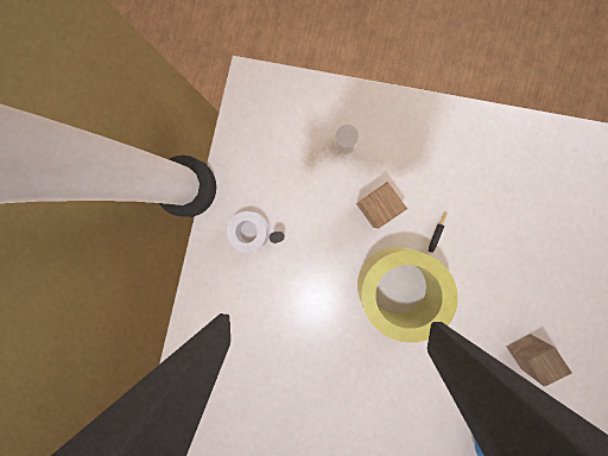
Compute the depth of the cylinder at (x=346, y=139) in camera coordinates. Close to 30.3 centimetres.
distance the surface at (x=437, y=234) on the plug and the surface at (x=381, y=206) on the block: About 9.2 centimetres, straight-line.
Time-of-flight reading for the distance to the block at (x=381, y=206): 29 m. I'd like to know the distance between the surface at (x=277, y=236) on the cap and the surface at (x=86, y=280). ~34.4 centimetres
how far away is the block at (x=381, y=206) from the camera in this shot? I think there's been a mix-up: it looks like 28.7 centimetres, not 29 m.
